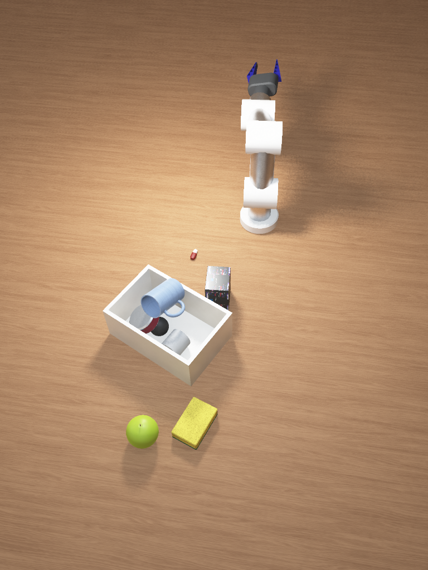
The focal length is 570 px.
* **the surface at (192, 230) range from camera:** 1.93 meters
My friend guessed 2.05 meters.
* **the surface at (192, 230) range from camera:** 1.93 meters
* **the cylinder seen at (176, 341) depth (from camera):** 1.6 meters
